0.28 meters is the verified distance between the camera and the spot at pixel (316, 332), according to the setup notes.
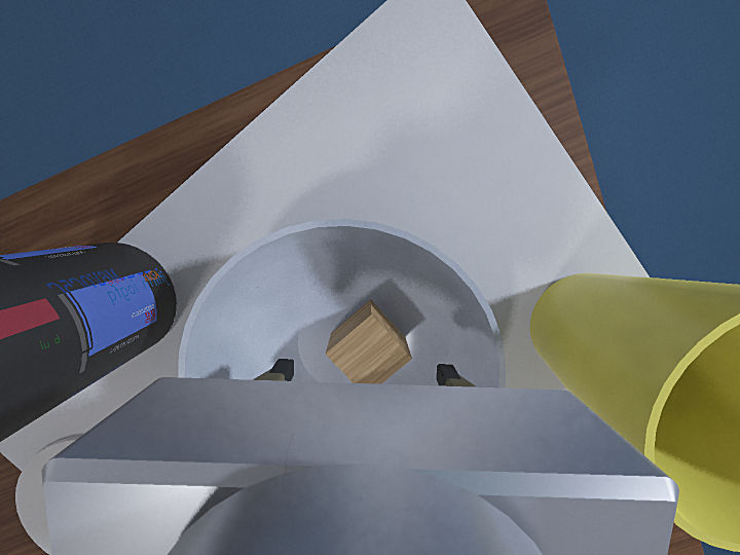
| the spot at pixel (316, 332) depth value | 0.28 meters |
